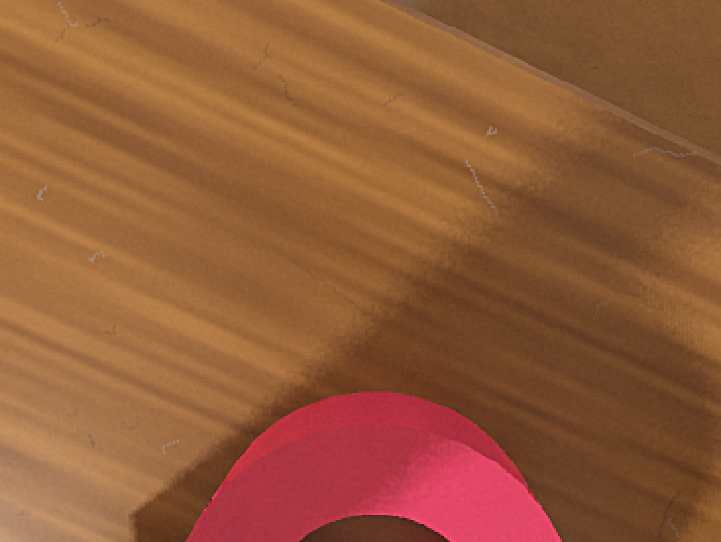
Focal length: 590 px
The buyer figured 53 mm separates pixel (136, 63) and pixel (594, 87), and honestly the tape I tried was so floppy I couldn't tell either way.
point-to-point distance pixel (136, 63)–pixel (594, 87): 689 mm
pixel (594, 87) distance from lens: 685 mm
